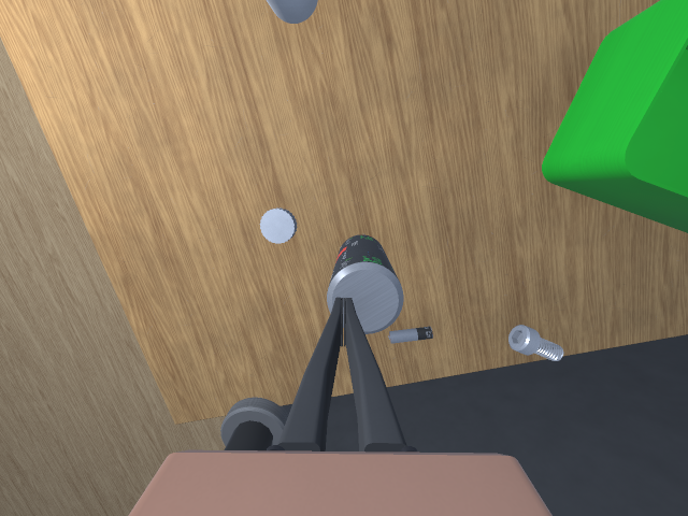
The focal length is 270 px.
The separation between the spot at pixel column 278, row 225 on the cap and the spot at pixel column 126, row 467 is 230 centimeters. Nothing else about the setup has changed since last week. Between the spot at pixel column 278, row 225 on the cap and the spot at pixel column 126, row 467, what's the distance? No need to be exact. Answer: 230 centimeters
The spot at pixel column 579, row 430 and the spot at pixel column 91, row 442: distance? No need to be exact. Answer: 244 centimeters
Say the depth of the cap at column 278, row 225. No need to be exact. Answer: 33 centimeters
